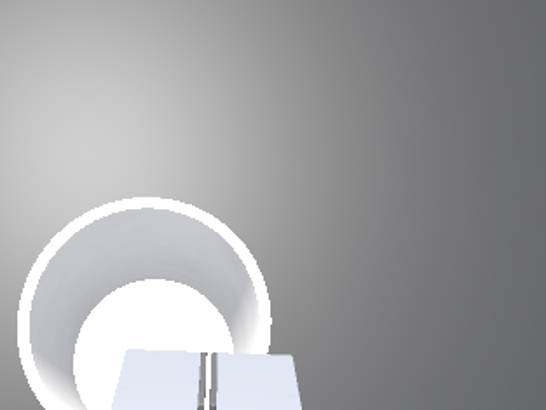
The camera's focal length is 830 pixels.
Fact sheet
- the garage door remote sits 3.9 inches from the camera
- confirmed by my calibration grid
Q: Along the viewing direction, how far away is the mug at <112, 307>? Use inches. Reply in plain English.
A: The mug at <112, 307> sits about 13.2 inches away.
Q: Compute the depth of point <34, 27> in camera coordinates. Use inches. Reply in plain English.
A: Depth: 14.5 inches.
